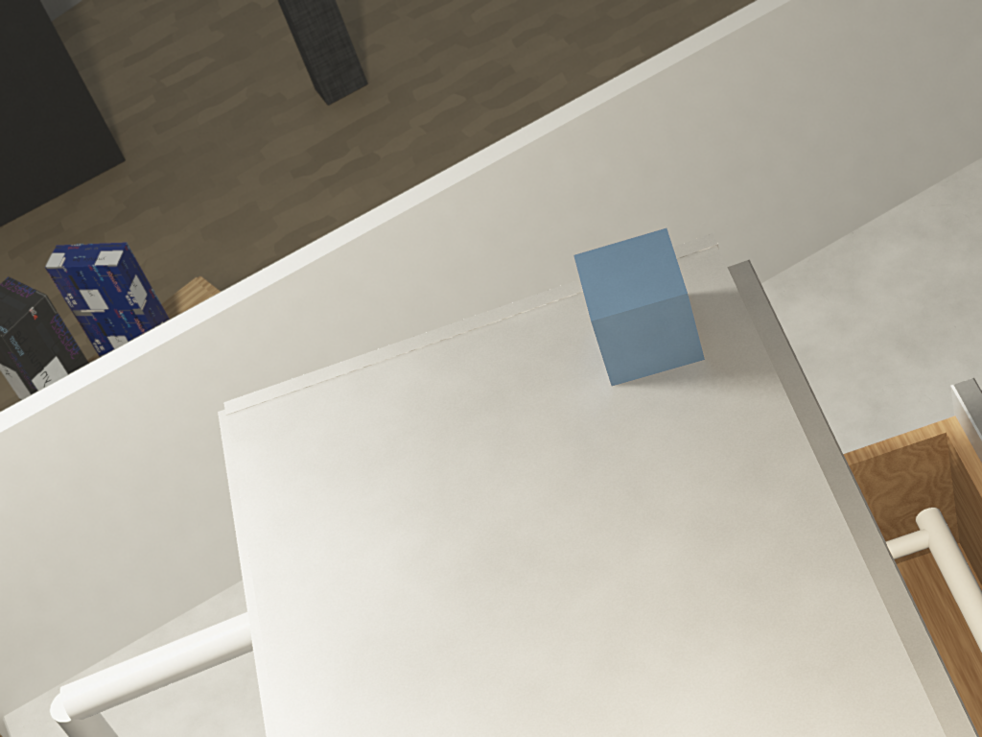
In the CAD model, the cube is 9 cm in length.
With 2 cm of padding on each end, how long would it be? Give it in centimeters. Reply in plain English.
That comes to 13 cm.

